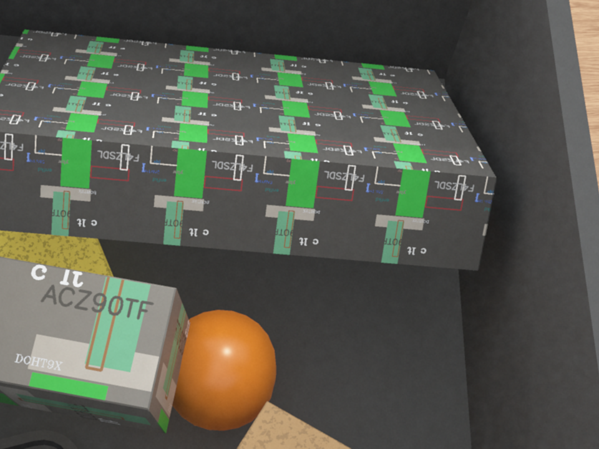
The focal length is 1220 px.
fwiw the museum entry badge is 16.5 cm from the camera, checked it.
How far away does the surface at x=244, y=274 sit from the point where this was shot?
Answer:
82.1 cm.
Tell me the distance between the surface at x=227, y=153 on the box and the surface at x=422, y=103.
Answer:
18.2 cm.
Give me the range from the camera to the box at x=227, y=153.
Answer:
67.2 cm.
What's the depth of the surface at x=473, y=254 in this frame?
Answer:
70.6 cm.
